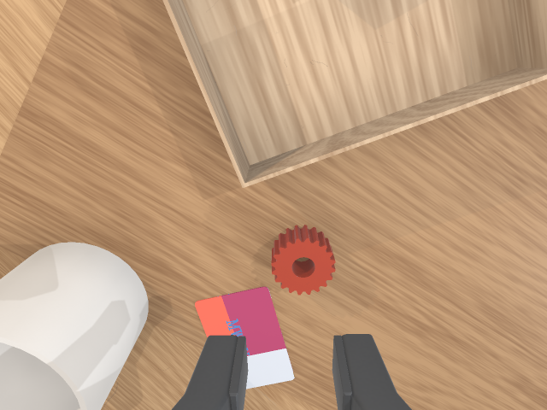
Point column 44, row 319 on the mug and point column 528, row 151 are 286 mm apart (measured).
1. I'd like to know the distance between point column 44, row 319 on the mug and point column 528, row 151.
286 mm
